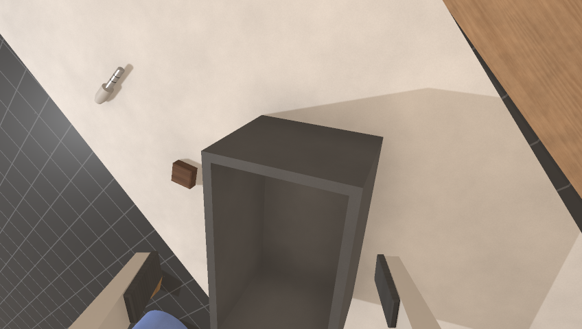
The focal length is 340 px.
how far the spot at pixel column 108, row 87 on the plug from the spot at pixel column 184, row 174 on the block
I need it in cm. 11.2 centimeters
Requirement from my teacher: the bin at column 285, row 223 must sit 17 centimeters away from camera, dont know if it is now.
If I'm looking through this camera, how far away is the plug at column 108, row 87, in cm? 33.2 centimeters
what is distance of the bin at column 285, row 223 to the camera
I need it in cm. 32.5 centimeters
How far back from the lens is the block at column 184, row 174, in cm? 33.6 centimeters
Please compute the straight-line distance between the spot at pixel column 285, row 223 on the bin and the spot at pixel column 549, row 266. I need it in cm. 21.2 centimeters
